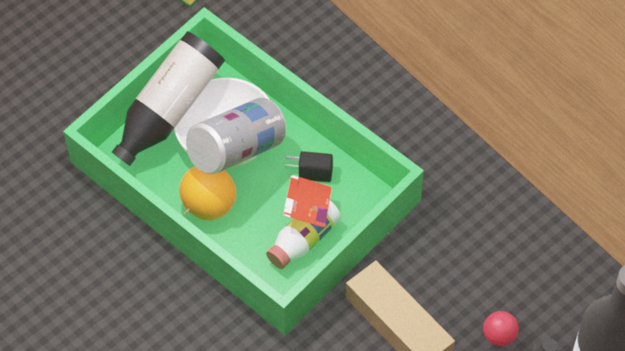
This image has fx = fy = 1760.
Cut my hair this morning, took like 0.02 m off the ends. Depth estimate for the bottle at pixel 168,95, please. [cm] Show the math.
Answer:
Physical size ≈ 6.1 cm
Edge pixels: (144, 86), (183, 116)
Size in the image = √((183 − 144)² + (116 − 86)²) = 49 px
Distance from the camera = focal length × physical size ÷ size in the image = 1760 × 6.1 ÷ 49 = 219.1 cm
